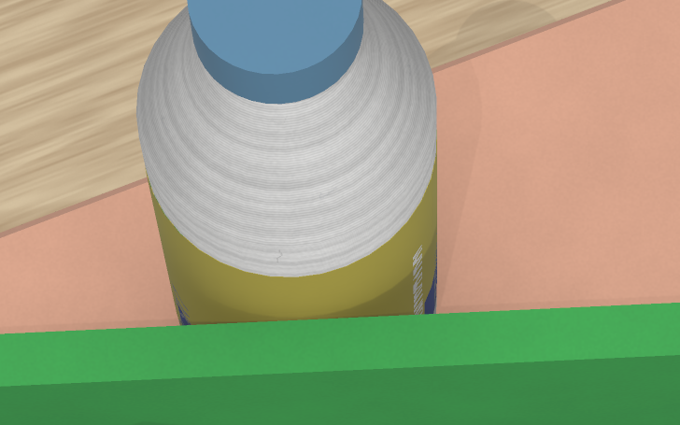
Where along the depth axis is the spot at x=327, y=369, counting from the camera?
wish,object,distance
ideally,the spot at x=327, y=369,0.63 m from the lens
0.64 m
